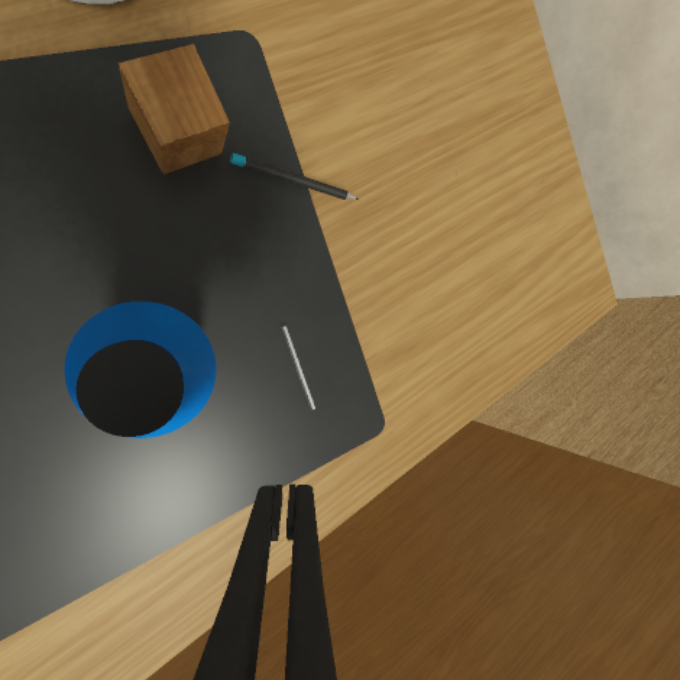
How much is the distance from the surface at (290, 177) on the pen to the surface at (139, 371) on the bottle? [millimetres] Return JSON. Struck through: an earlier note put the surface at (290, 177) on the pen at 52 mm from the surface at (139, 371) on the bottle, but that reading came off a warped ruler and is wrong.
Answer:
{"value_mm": 223}
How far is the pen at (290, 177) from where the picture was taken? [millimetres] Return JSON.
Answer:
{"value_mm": 286}
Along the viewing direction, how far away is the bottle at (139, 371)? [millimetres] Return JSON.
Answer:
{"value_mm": 109}
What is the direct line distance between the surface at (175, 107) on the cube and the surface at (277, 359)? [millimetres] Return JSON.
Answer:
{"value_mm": 177}
